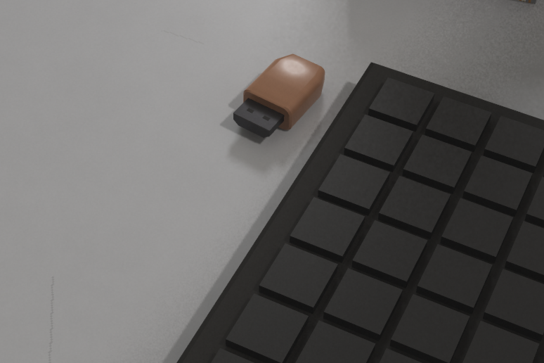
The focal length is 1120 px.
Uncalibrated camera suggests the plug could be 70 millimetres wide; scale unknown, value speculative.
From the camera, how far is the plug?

approximately 361 millimetres

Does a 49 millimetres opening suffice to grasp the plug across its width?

yep

